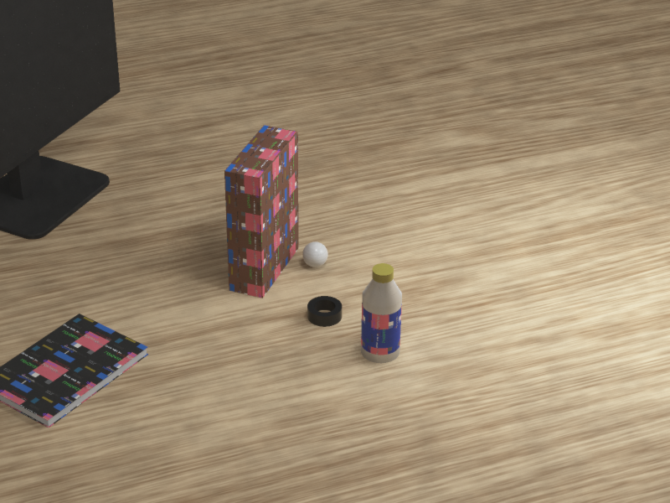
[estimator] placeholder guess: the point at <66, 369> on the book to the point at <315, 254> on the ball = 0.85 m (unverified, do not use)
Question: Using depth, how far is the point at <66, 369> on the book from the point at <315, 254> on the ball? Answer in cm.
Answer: Approximately 44 cm

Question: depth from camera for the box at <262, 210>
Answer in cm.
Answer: Approximately 210 cm

